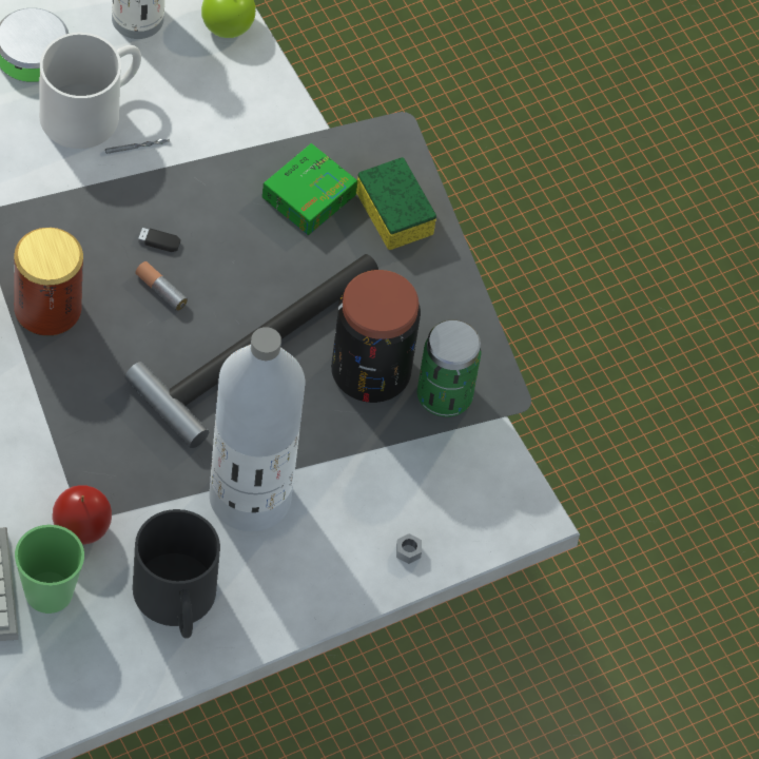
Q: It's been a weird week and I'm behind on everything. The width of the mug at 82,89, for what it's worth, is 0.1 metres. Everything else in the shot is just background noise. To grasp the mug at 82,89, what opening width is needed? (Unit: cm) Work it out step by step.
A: Physical size = 10.0 cm (as stated)
Answer: 10.0 cm
